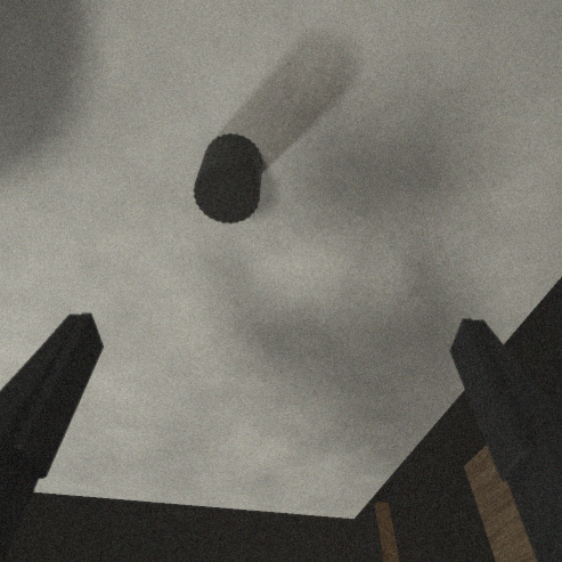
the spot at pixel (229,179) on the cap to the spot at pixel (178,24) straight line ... 50 mm
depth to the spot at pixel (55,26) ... 133 mm
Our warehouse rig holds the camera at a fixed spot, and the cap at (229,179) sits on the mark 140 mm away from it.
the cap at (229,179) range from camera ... 140 mm
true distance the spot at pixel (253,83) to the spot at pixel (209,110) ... 19 mm
